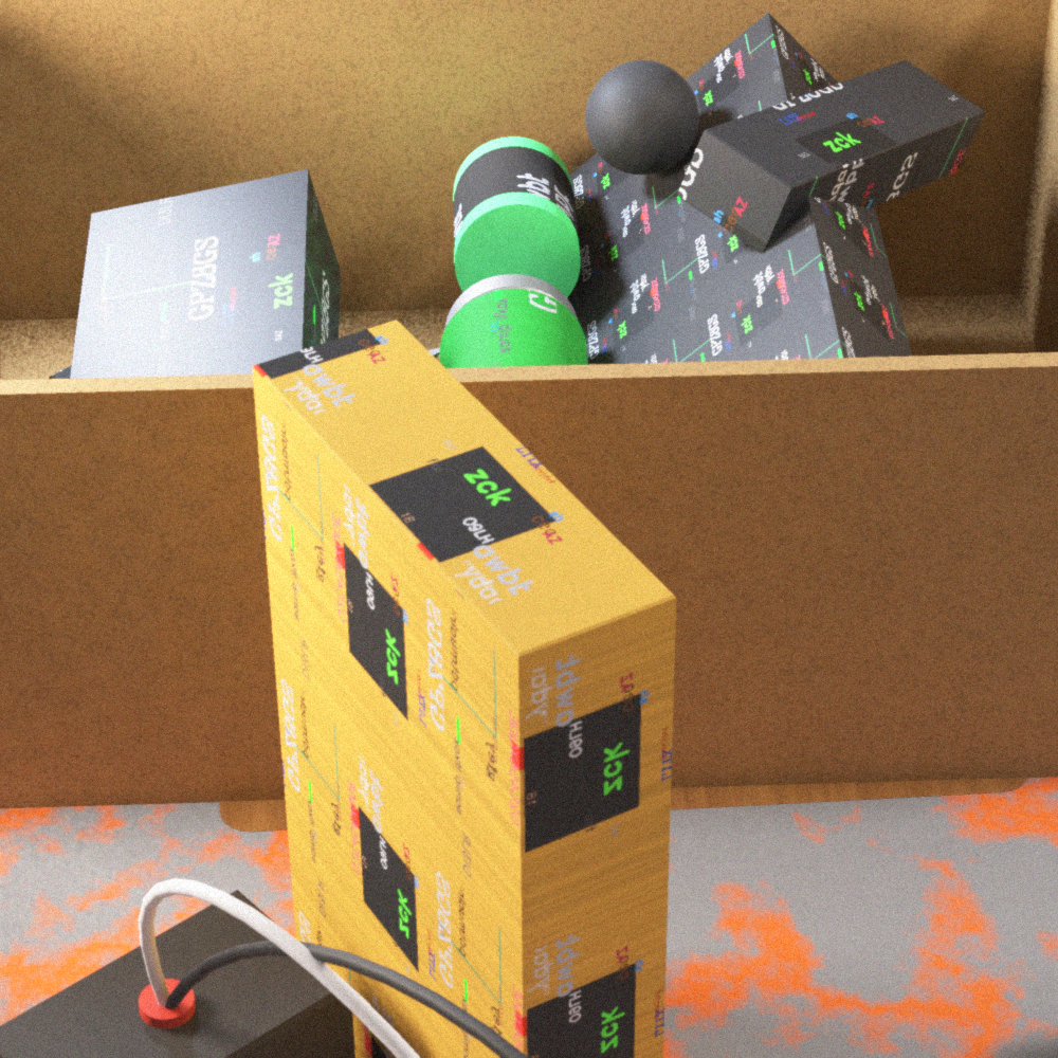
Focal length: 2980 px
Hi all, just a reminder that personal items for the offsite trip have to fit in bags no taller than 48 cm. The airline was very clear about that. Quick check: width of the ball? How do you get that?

Depth ~ 144.1 cm
Edge pixels: (585, 117), (698, 117)
Size in pixels = 698 - 585 = 113 px
Real size = depth * size in pixels / focal length = 144.1 * 113 / 2980 = 5.5 cm
